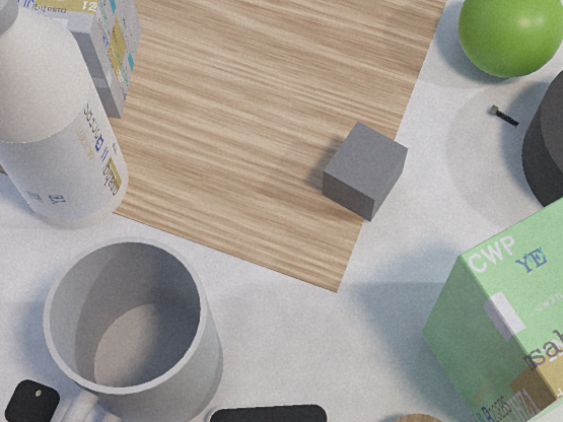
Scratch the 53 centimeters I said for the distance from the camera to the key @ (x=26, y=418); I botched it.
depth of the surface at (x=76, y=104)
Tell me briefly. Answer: Around 44.9 centimeters.
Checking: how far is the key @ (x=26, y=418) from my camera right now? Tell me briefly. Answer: Maybe 50.8 centimeters.
